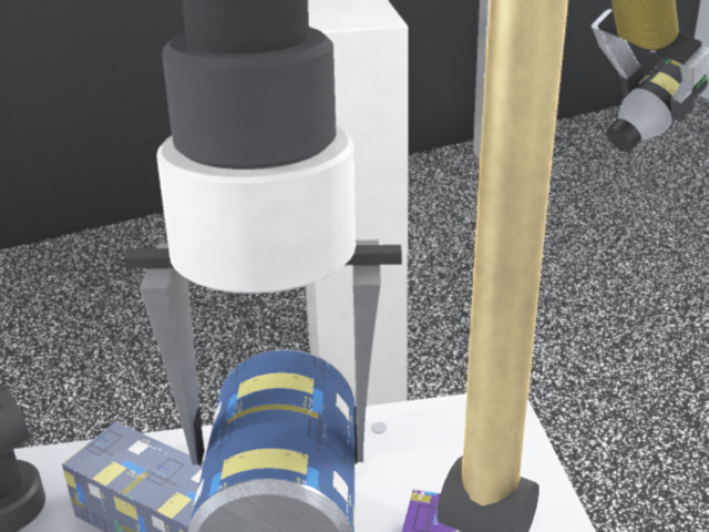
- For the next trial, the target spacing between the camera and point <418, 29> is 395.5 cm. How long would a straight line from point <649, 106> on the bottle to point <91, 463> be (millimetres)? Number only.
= 616
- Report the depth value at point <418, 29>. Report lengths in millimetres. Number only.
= 3355
